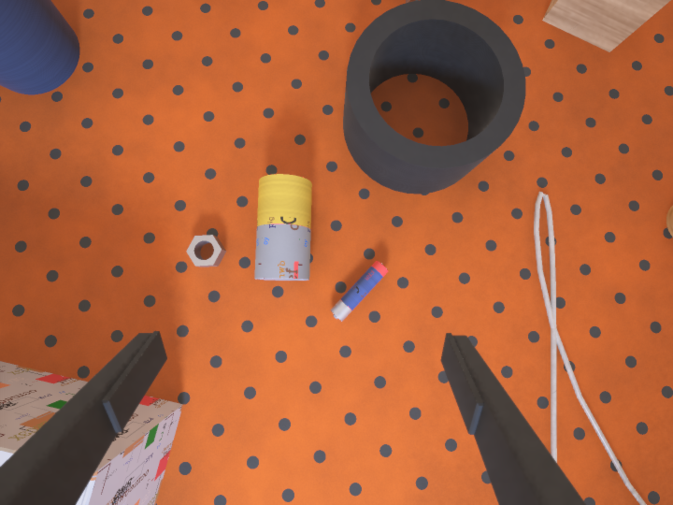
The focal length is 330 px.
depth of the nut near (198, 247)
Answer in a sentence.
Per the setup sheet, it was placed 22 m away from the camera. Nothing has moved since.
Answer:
I think there's been a mix-up: it looks like 21.5 centimeters, not 22 m.
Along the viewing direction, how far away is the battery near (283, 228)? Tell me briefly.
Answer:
Looks like 18.9 centimeters.
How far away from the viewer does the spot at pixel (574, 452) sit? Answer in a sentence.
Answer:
The spot at pixel (574, 452) sits about 21 centimeters away.
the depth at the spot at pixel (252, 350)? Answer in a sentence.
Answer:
The spot at pixel (252, 350) sits about 21.3 centimeters away.
